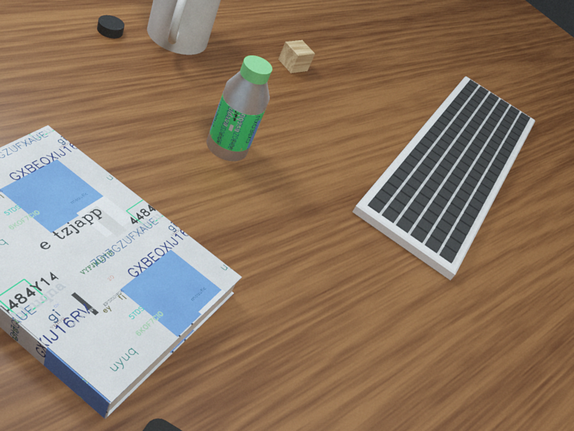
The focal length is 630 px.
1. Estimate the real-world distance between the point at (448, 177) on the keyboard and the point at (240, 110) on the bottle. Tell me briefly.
Around 30 cm.
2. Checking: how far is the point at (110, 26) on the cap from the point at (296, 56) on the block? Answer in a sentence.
I'd say 24 cm.
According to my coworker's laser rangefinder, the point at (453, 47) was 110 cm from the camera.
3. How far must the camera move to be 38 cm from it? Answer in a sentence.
Going by the figure you gave, it's 72 cm.
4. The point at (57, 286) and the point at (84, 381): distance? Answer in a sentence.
I get 8.2 cm.
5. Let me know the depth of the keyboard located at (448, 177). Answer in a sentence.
That's 79.5 cm.
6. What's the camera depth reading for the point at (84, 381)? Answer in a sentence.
The depth is 44.2 cm.
